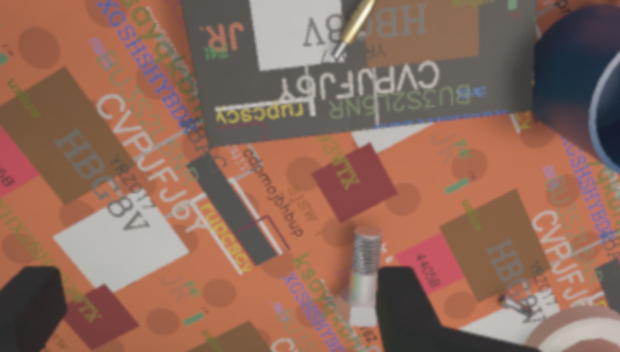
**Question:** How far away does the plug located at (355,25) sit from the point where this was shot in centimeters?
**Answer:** 31 centimeters

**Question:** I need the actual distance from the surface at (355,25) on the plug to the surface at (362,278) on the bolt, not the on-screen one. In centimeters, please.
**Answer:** 17 centimeters

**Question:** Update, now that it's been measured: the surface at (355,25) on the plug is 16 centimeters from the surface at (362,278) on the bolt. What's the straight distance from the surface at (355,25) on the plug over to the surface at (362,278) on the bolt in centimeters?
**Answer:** 16 centimeters

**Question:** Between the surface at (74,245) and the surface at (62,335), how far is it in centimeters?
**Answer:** 7 centimeters

